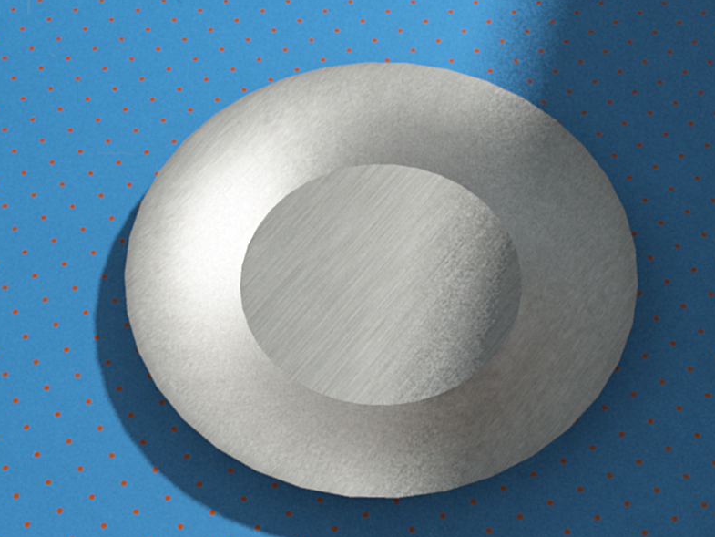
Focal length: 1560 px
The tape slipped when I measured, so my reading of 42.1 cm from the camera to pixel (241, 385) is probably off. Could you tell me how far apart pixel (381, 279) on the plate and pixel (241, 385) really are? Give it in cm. 5.9
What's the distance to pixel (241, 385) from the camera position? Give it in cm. 47.2
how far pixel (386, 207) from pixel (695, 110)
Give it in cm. 11.5
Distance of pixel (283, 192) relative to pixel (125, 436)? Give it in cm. 9.8
